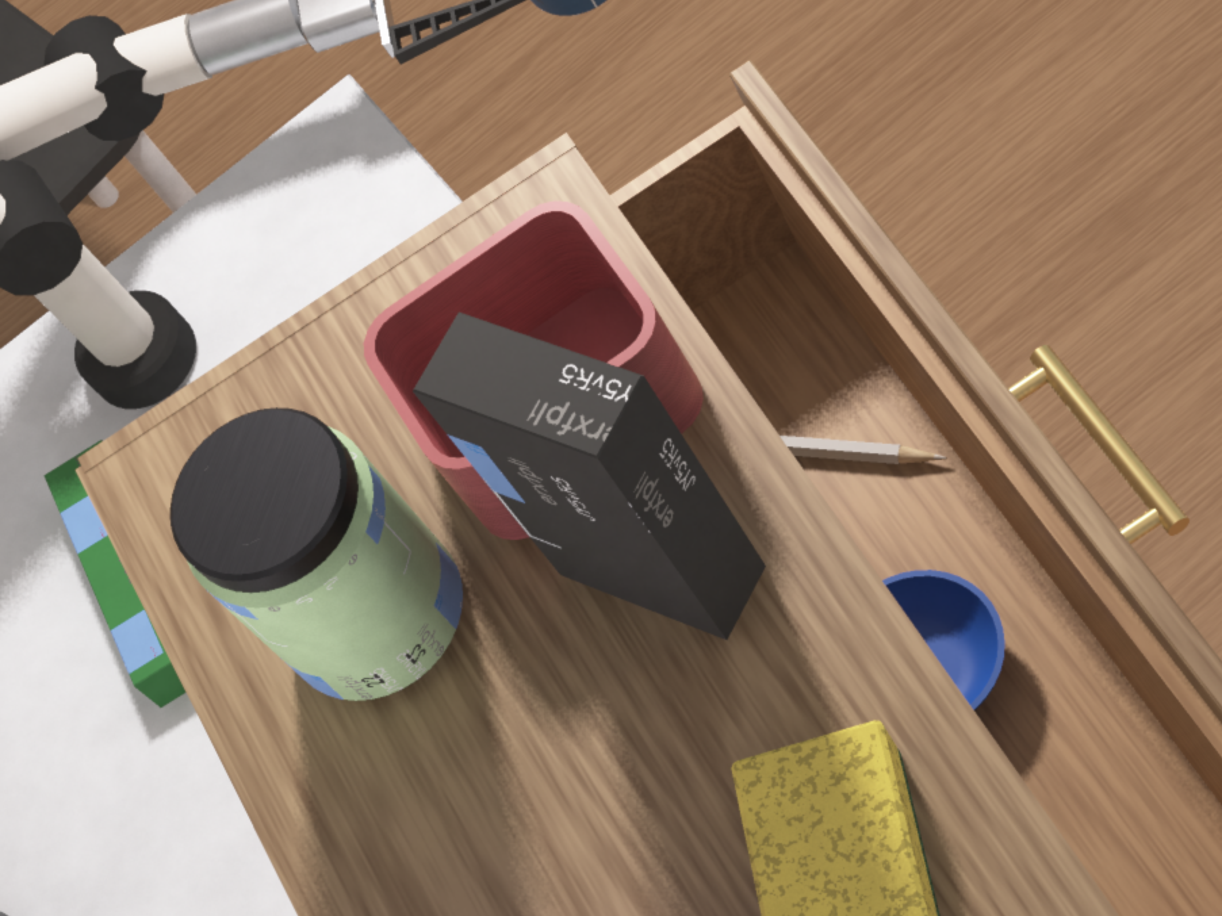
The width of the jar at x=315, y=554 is 7.9 centimeters.
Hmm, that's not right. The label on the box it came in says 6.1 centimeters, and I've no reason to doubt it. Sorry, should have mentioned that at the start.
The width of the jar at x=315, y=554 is 6.1 centimeters.
